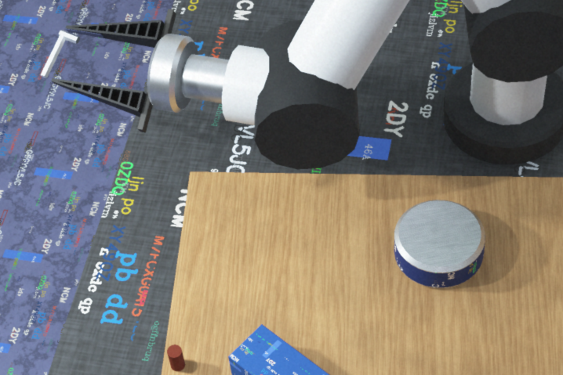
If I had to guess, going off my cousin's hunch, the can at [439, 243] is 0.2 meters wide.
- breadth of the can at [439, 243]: 0.08 meters.
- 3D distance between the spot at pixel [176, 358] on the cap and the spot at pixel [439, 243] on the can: 0.27 meters.
